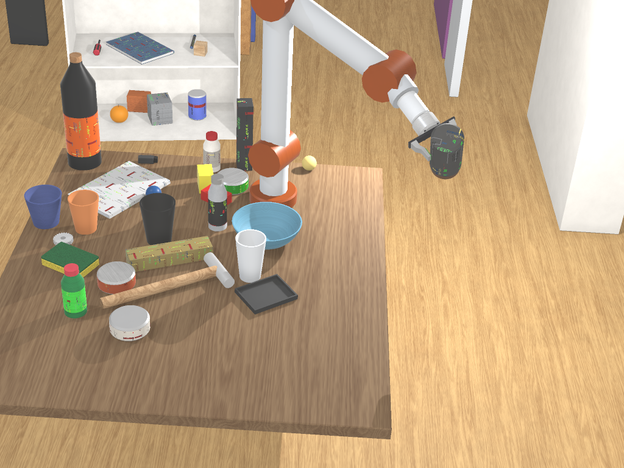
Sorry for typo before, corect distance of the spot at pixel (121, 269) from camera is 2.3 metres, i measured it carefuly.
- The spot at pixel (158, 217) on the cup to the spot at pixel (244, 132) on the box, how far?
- 0.42 metres.
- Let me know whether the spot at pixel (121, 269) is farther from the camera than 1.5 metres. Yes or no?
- Yes.
